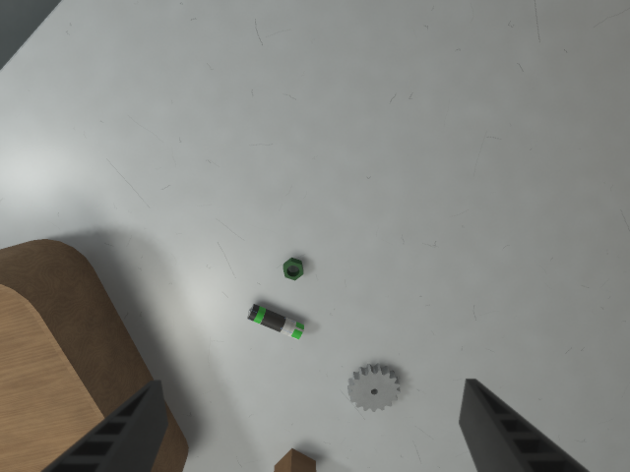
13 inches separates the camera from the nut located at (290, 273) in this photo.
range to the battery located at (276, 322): 13 inches
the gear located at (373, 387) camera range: 14 inches
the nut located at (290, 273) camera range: 13 inches
